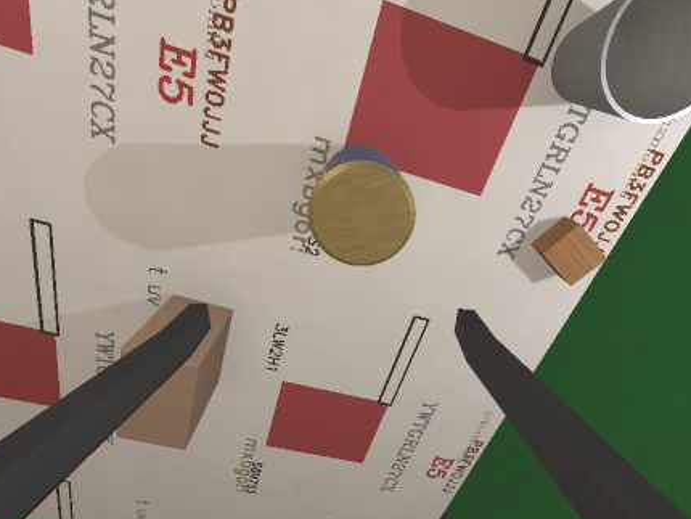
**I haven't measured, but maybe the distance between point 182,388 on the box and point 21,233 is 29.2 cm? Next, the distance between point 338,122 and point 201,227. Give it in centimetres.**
16.7

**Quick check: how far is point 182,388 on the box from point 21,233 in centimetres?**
22.8

